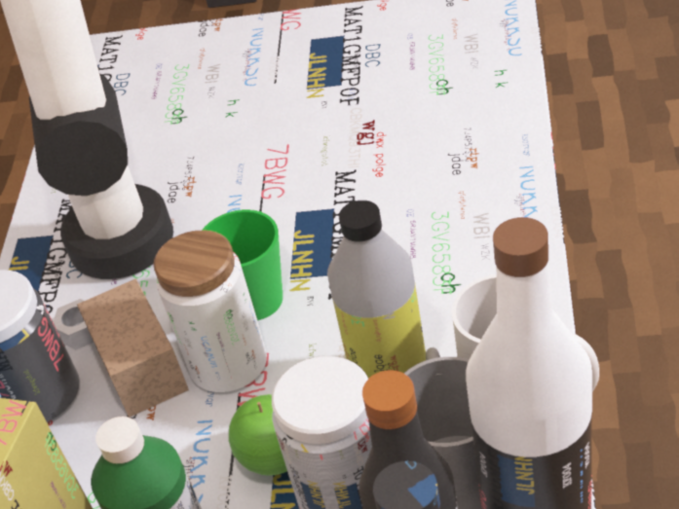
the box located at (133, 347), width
approx. 55 mm
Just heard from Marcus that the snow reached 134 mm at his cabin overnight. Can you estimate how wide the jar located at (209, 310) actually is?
approx. 66 mm
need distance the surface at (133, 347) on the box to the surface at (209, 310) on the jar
approx. 90 mm
